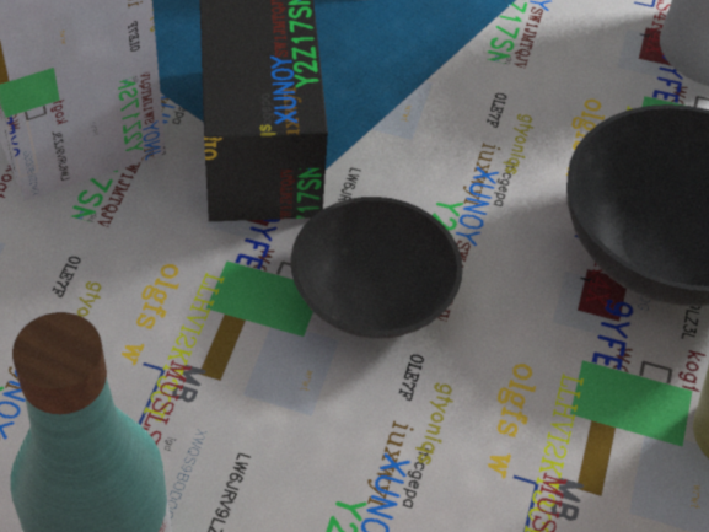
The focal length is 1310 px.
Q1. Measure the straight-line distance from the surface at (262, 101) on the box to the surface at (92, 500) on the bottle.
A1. roughly 295 millimetres

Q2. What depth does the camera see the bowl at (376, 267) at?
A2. roughly 726 millimetres

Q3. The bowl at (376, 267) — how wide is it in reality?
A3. roughly 86 millimetres

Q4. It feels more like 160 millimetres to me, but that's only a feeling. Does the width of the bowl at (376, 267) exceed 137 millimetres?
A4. nope

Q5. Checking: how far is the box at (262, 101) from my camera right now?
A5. roughly 707 millimetres

